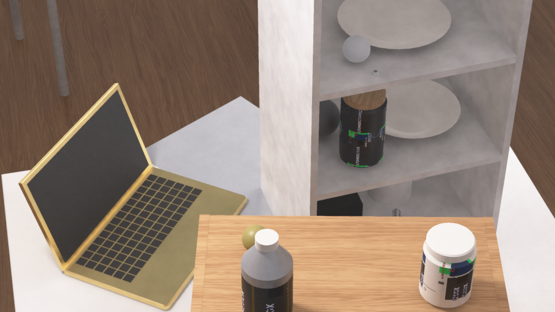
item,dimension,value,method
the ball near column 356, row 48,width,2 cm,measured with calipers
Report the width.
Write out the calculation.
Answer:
Actual size = 2.0 cm (given)
There's nothing to calculate: the width is 2.0 cm.
